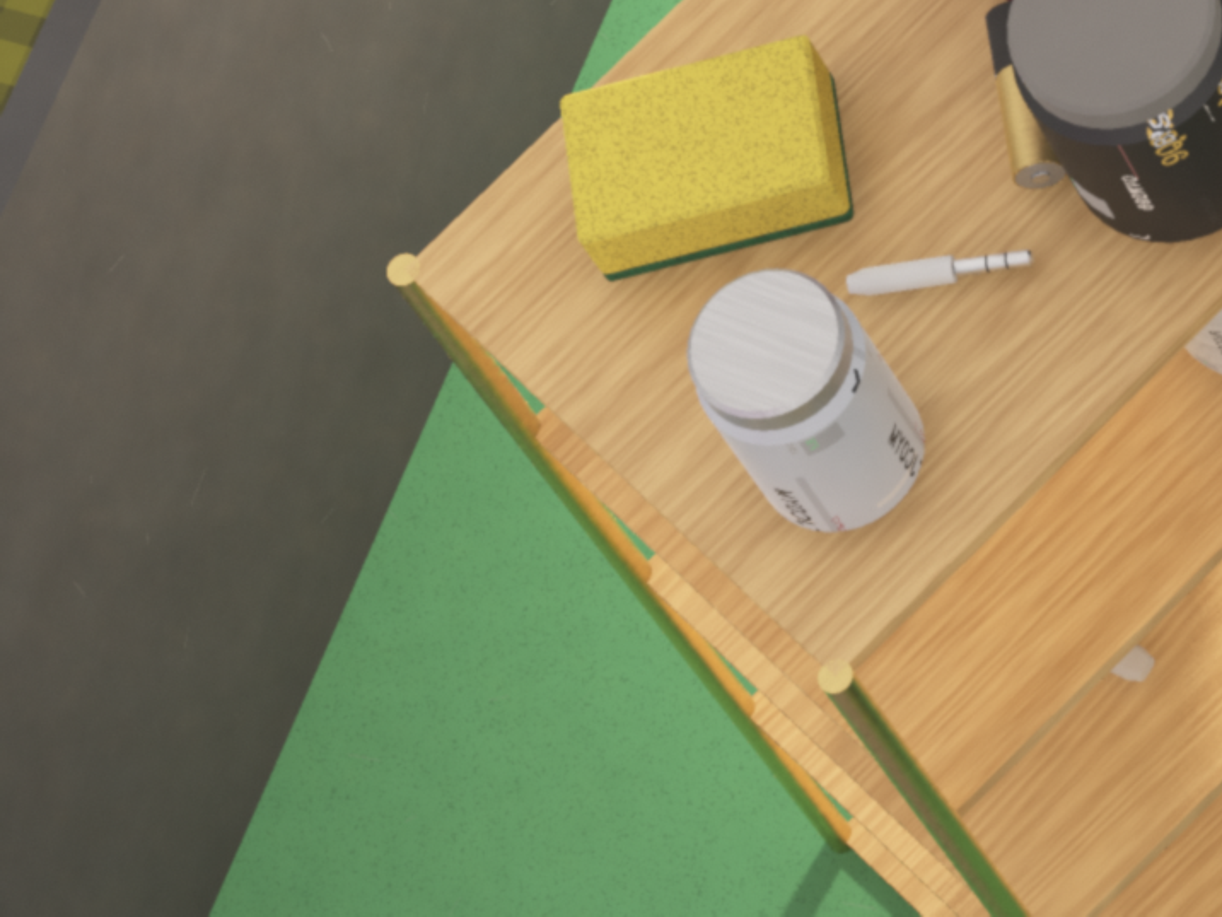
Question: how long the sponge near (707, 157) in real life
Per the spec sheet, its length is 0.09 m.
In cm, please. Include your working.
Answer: Physical size = 9.0 cm (from the question)
There's nothing to calculate: the length is 9.0 cm.
